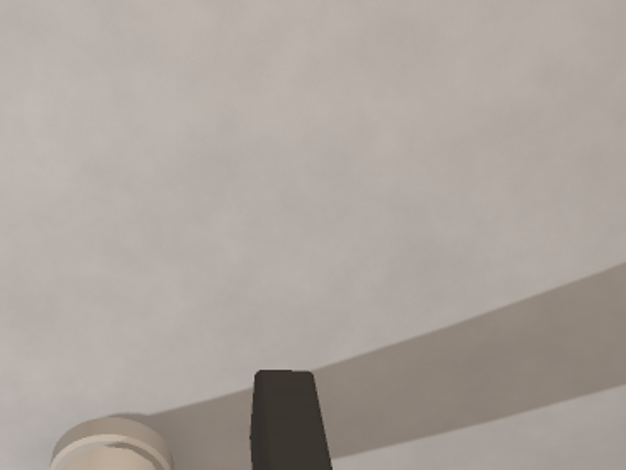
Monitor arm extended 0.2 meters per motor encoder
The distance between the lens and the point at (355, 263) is 0.467 meters.
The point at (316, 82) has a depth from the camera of 0.408 meters.
